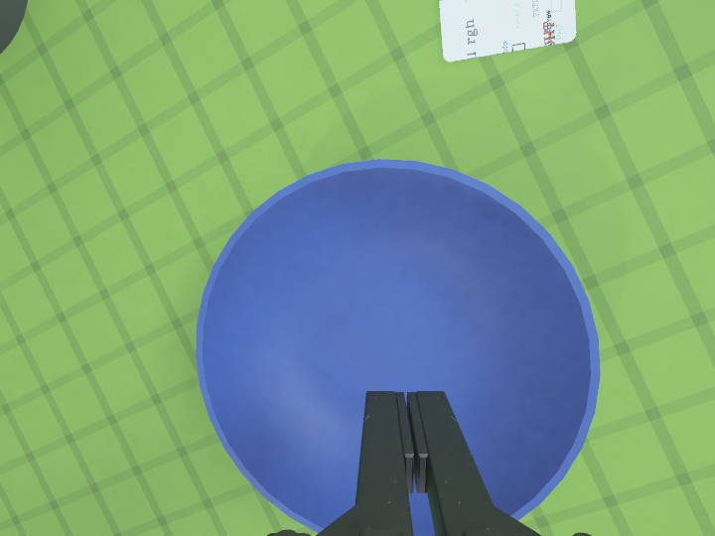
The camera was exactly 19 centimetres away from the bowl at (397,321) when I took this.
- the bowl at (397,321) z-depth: 19 centimetres.
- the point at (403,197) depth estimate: 16.5 centimetres.
